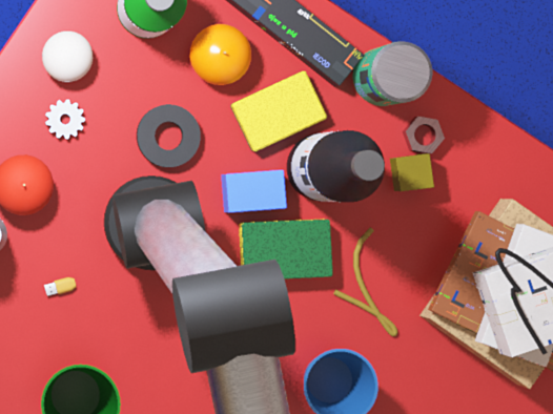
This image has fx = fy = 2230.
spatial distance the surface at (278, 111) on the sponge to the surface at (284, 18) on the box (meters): 0.11
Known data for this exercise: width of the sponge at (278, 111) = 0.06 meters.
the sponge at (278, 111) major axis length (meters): 0.1
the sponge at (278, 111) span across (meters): 0.06
